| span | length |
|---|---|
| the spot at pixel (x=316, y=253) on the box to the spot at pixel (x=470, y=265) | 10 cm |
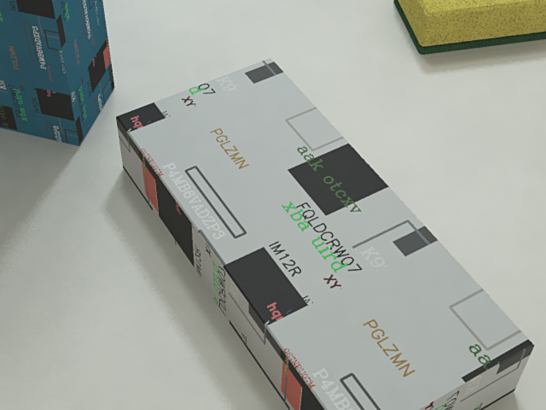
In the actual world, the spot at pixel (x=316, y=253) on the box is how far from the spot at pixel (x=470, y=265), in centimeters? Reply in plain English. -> You said it's 10 centimetres.
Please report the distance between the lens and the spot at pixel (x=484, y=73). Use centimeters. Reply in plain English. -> The camera is 60.2 centimetres from the spot at pixel (x=484, y=73).
